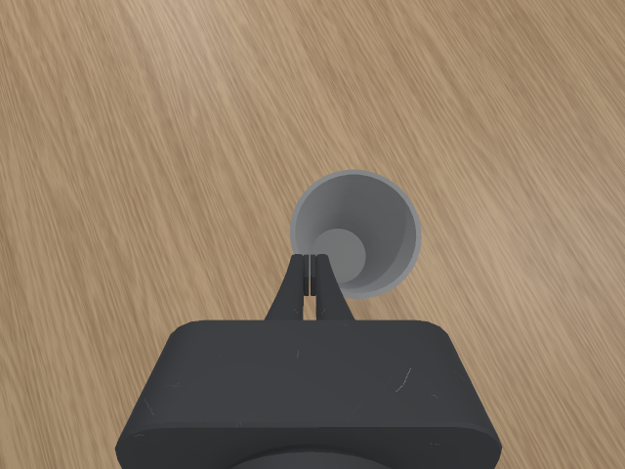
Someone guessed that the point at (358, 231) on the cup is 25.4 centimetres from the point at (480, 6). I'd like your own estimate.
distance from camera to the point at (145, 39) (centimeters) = 30.9
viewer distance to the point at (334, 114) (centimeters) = 29.9
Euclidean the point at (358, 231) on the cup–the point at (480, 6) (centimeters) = 27
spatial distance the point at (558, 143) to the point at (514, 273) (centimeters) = 13.1
